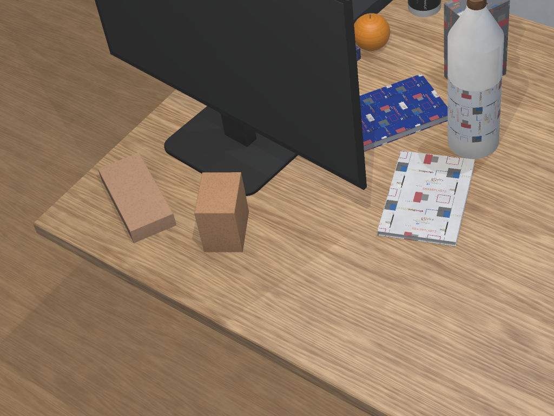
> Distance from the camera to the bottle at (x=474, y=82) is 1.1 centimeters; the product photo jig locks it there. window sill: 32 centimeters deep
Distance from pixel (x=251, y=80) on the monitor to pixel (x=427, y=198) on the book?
Roughly 35 centimeters.
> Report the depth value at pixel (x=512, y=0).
Roughly 230 centimeters.
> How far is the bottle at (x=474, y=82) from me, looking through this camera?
About 175 centimeters, going by the photo. Is 1.1 centimeters a typo?
